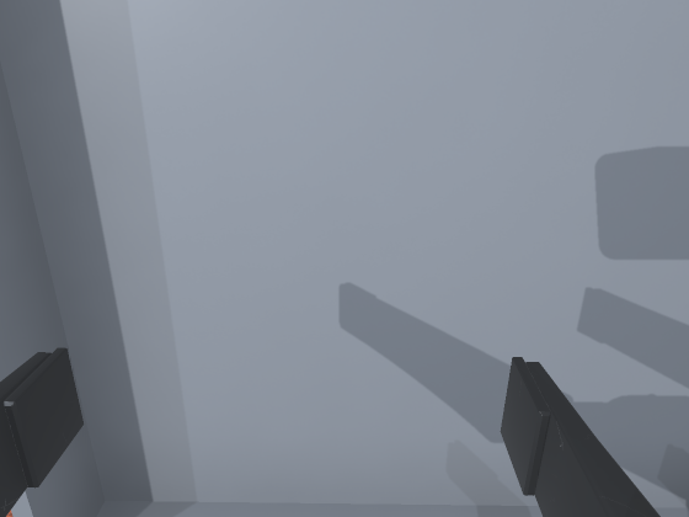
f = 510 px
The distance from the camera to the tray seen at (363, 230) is 6.2 inches.
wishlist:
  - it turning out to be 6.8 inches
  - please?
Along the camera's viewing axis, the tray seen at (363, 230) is 6.2 inches out.
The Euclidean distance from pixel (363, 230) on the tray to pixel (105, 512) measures 6 inches.
